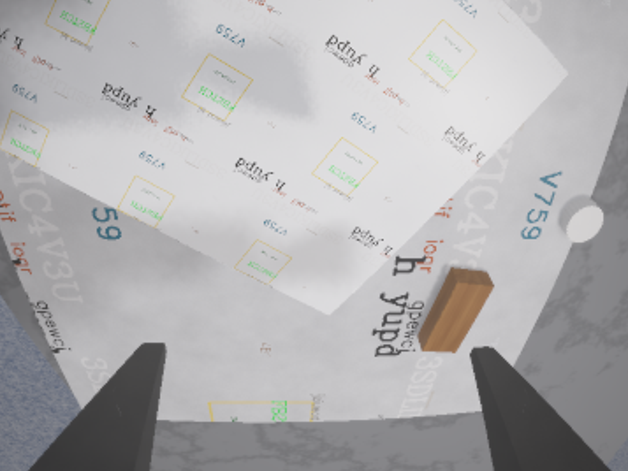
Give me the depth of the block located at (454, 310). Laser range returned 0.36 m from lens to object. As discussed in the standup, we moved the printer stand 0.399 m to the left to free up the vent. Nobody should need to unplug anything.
It's 0.36 m away.

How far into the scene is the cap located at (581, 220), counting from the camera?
0.325 m from the camera.

